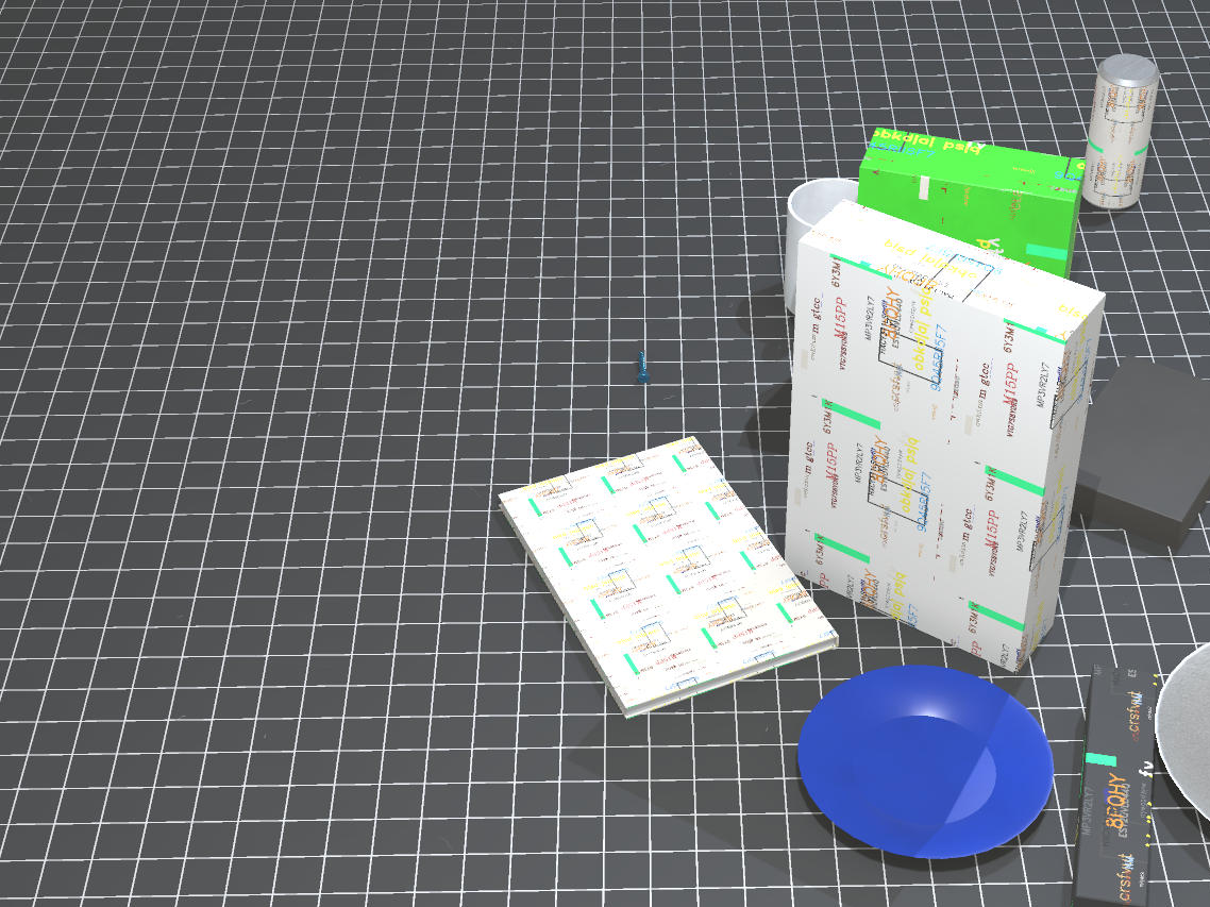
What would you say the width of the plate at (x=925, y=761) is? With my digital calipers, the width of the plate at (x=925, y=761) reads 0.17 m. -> 0.17 m
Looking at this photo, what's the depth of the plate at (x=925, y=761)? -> About 1.46 m
